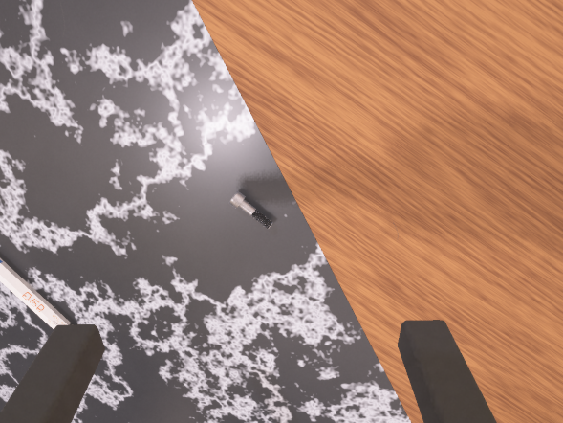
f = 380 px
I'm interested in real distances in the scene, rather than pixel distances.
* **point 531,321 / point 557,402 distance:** 0.057 metres
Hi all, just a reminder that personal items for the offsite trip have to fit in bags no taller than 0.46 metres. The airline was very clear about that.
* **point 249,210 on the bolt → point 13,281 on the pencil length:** 0.171 metres
